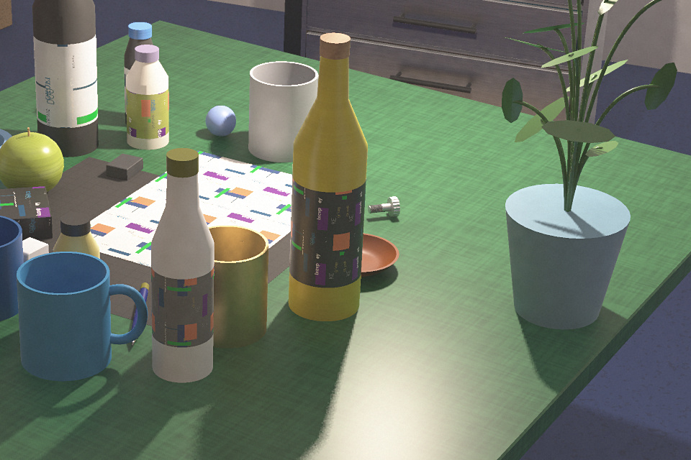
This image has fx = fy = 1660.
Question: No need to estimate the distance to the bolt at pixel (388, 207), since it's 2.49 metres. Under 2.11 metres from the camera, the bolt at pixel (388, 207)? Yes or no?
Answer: no

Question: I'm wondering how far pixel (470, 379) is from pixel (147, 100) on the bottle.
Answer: 0.83 metres

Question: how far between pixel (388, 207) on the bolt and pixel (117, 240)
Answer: 0.41 metres

